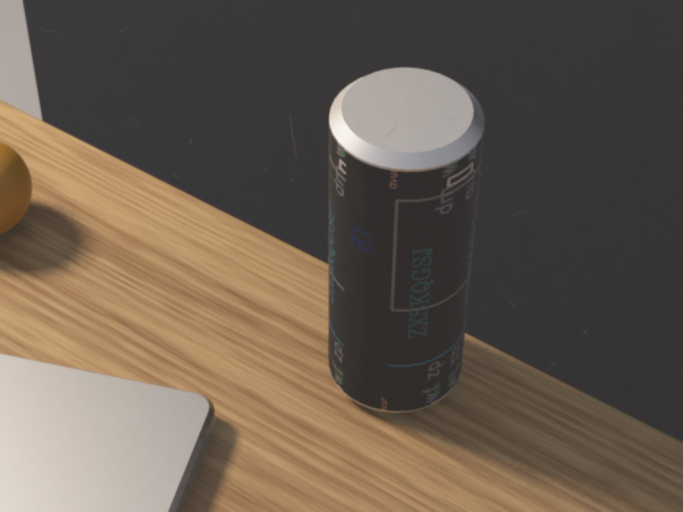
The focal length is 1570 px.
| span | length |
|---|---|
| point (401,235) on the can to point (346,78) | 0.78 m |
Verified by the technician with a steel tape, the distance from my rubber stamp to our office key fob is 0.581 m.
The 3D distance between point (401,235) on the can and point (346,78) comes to 0.78 m.
